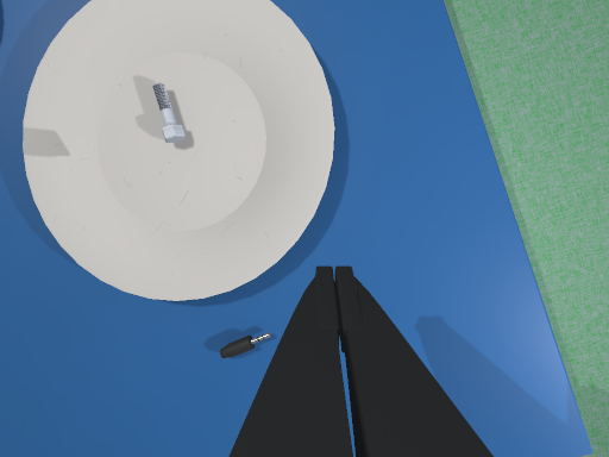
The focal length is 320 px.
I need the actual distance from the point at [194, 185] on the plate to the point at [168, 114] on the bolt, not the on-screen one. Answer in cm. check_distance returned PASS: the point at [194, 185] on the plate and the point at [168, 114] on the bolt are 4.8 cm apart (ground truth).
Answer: 4.8 cm
